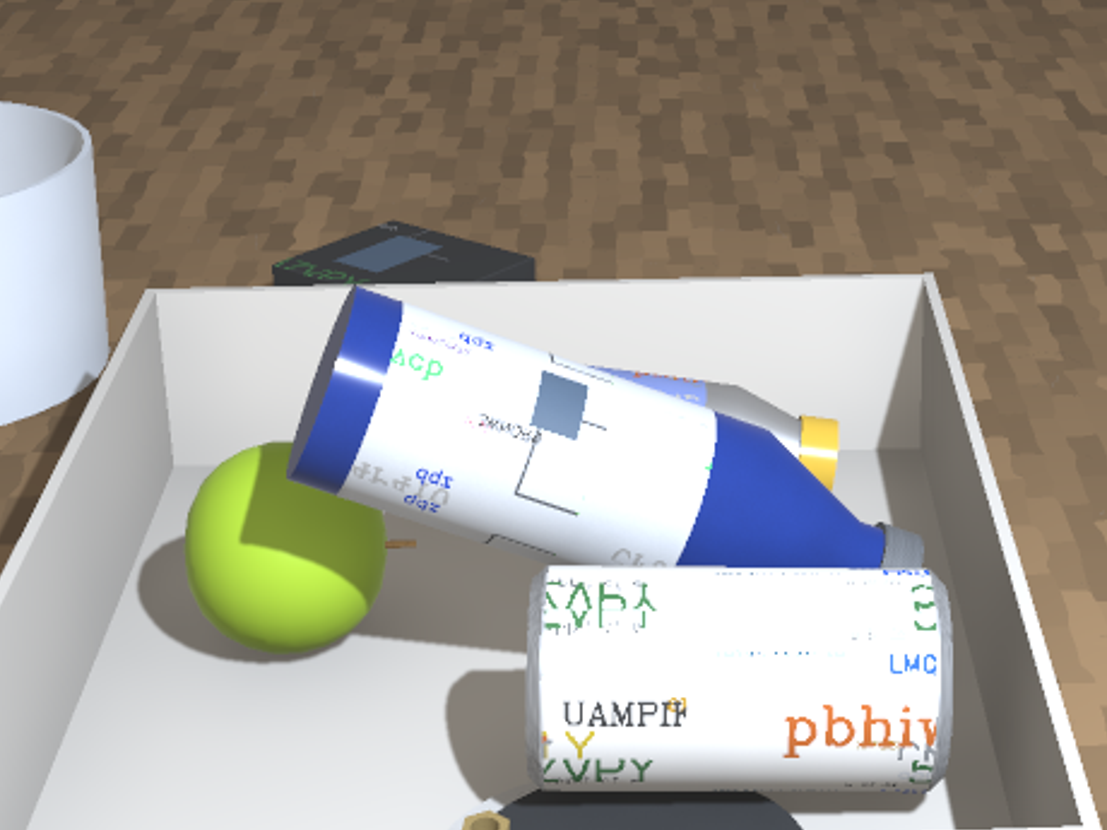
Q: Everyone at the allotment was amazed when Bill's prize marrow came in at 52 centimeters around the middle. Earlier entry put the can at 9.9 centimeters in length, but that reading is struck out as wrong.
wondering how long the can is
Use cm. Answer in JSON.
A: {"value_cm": 12}
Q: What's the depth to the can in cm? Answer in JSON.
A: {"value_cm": 73.2}
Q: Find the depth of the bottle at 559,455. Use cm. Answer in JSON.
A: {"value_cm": 77}
